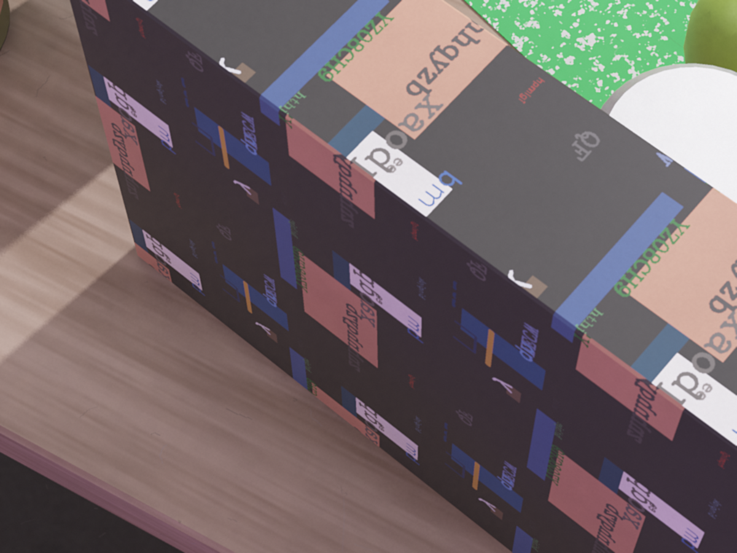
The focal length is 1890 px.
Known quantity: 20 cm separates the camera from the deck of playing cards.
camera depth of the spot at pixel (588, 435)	52 cm
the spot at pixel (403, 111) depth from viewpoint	50 cm
